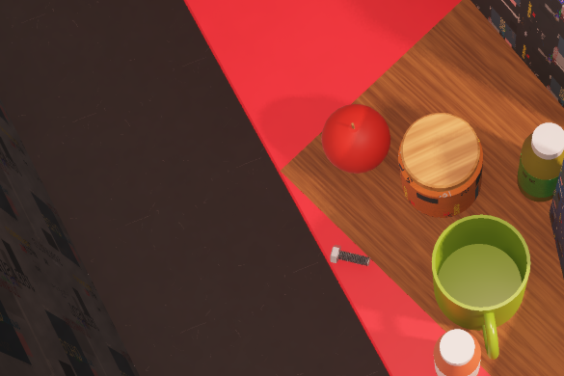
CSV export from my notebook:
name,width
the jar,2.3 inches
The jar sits 32.9 inches from the camera.
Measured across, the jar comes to 2.3 inches.
